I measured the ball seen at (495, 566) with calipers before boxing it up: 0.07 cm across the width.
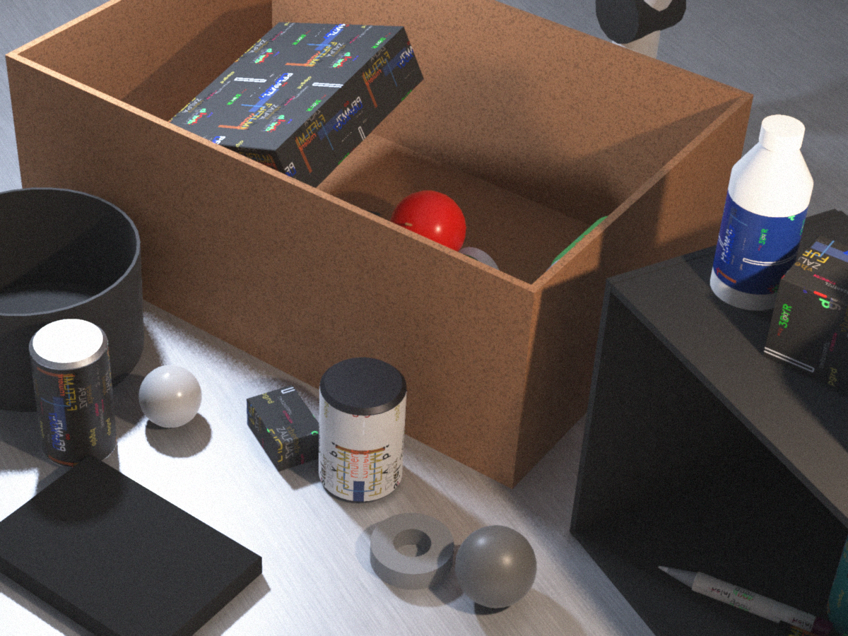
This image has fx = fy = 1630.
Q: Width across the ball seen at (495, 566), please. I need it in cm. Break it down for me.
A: 0.07 cm can't be right, so I'll go by the picture.
Distance ≈ 131.1 cm
Edges: (455, 566), (536, 566)
Size in the image = 536 - 455 = 81 px
Actual size = distance * size in the image / focal length = 131.1 * 81 / 1630 = 6.5 cm
